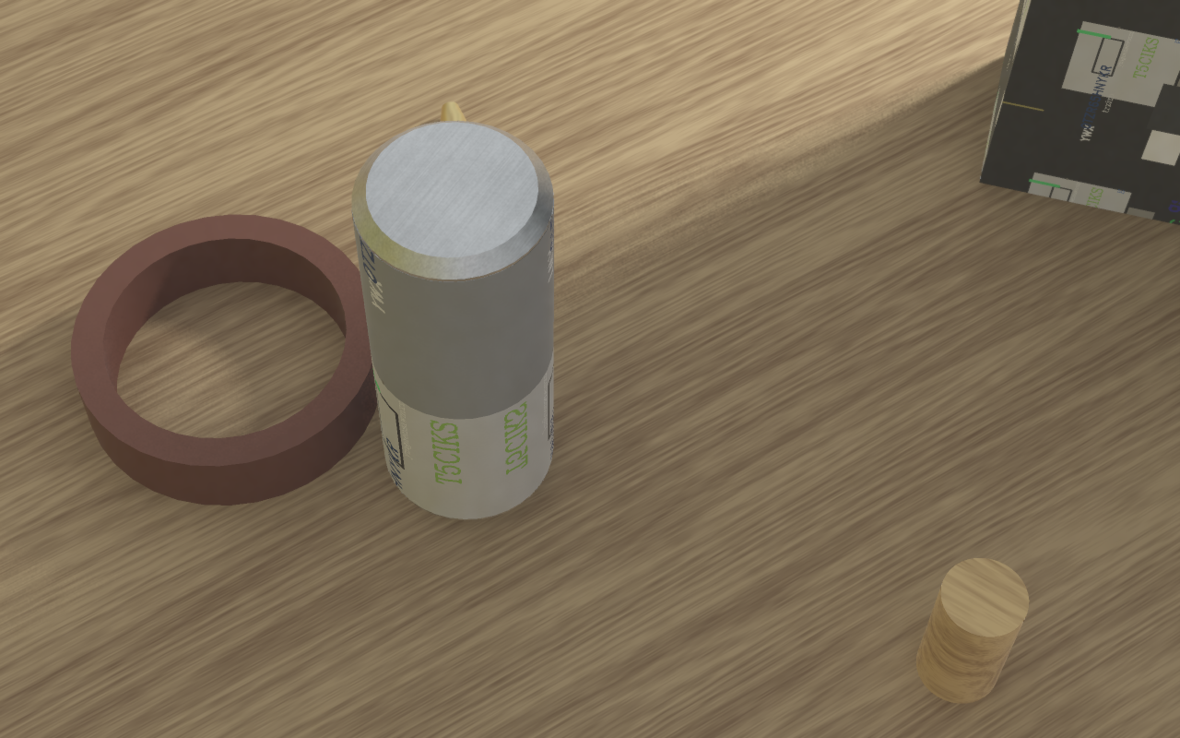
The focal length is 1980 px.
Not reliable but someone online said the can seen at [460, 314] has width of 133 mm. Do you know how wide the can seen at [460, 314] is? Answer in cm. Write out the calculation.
Distance ≈ 54.4 cm
Edge pixels: (367, 320), (553, 320)
Apparent size = 553 - 367 = 186 px
Physical size = distance * apparent size / focal length = 54.4 * 186 / 1980 = 5.1 cm
